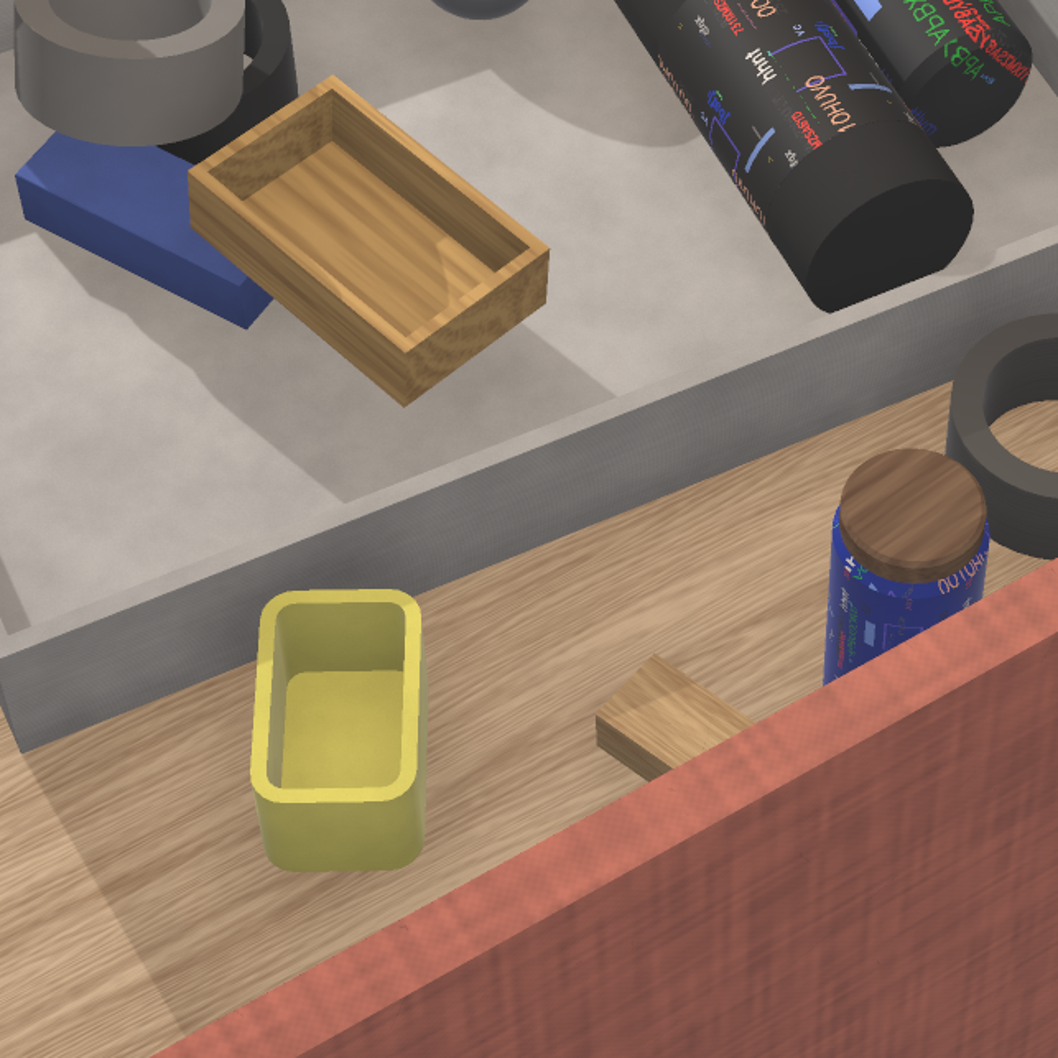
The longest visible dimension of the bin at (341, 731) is 0.12 meters.
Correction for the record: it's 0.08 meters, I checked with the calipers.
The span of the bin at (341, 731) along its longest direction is 0.08 meters.
